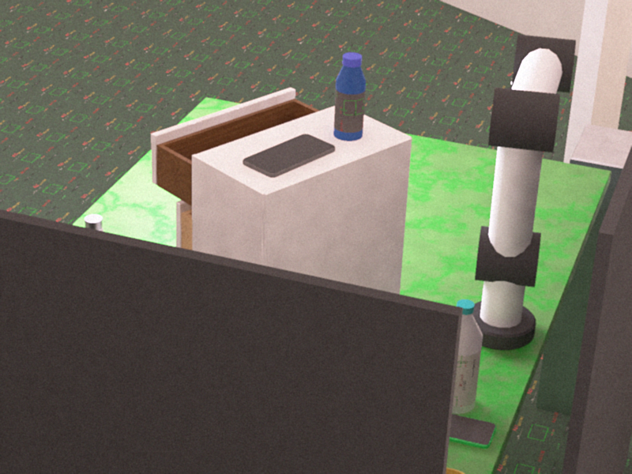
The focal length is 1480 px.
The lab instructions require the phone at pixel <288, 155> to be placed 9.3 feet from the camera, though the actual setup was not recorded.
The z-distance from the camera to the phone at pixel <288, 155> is 7.6 feet.
